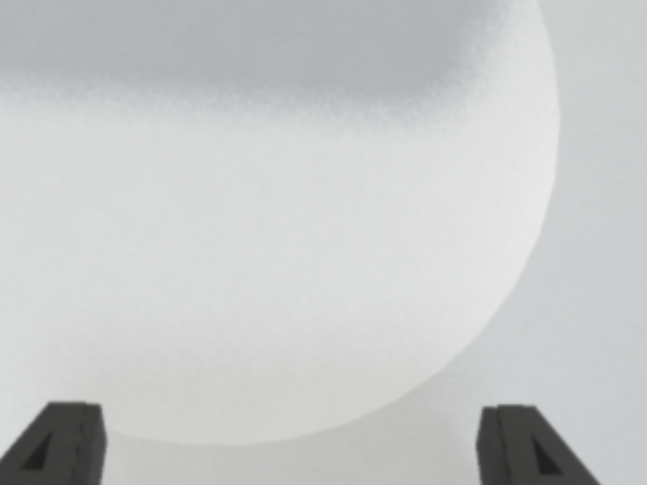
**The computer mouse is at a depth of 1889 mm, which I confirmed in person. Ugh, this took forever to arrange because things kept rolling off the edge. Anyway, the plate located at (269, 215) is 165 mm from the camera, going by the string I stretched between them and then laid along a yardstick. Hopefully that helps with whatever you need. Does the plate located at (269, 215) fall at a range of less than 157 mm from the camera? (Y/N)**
N

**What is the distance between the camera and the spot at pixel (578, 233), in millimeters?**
It's 162 mm away.

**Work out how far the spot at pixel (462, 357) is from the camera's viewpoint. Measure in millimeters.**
The depth is 174 mm.

